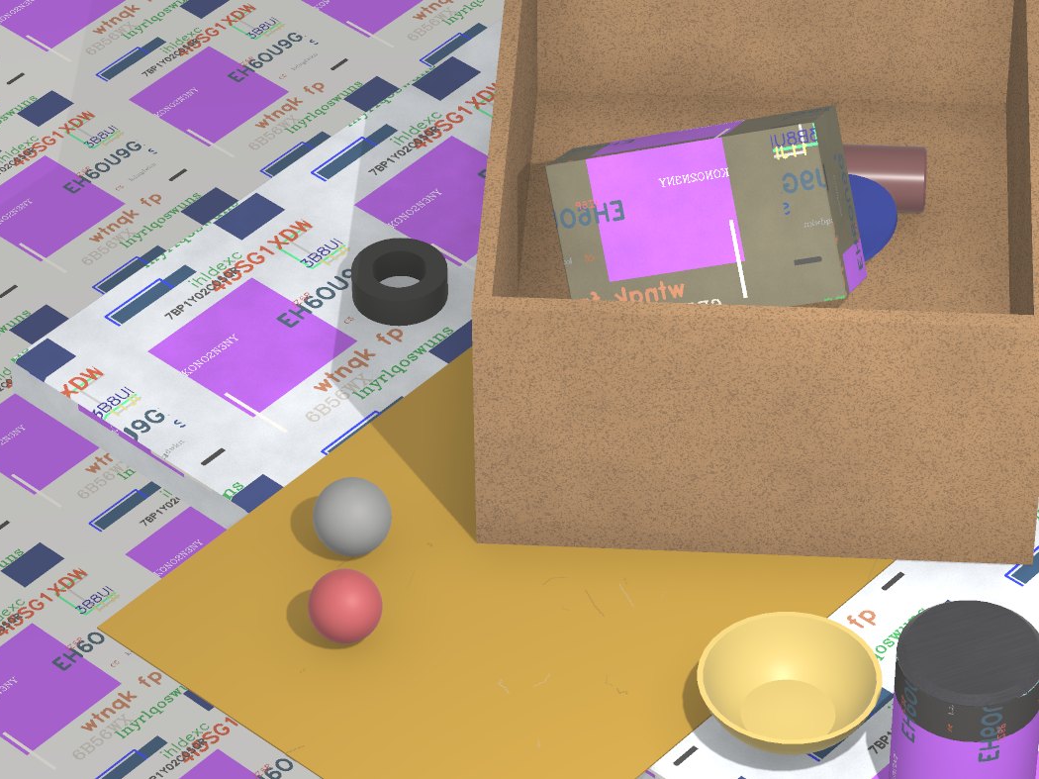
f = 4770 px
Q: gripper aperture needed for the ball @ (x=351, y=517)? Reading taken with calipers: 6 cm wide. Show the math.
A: Physical span = 6.0 cm (your figure)
No estimate is needed, so the answer is 6.0 cm.
